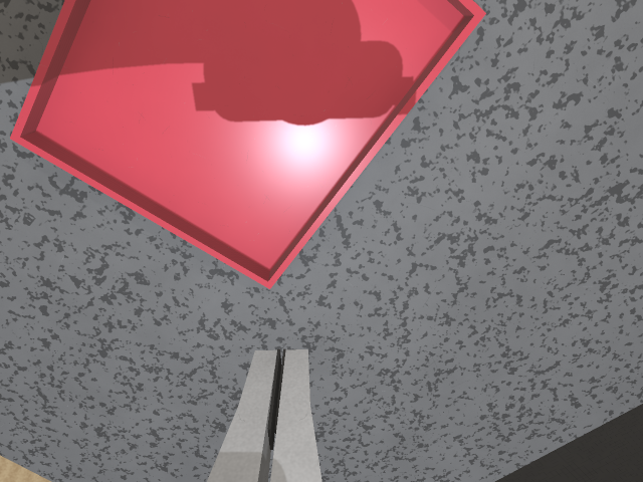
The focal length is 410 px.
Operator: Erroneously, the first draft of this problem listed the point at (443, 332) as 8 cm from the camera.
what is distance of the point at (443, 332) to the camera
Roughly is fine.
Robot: 36 cm
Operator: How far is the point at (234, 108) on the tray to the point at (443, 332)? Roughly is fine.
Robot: 25 cm
